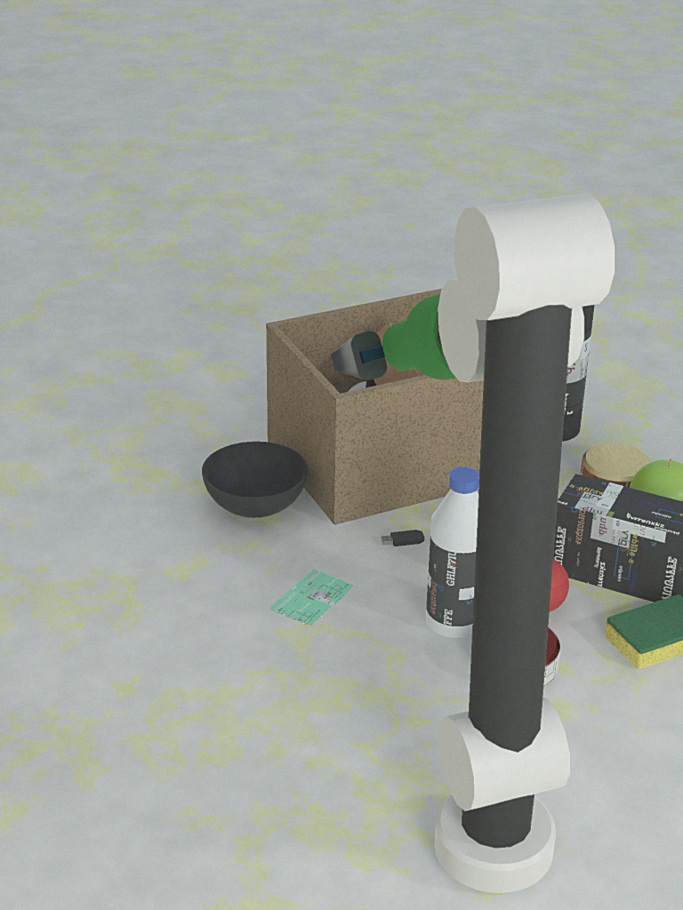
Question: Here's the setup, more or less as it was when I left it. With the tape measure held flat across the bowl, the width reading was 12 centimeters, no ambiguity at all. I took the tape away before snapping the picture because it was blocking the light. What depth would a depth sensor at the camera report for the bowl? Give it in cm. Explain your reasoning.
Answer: Real size = 12.0 cm (as stated)
Endpoints: (203, 479), (305, 479)
Size in the image = 305 - 203 = 102 px
Focal length ≈ 1510 px
Depth = focal length × real size / size in the image = 1510 × 12.0 / 102 = 177.6 cm
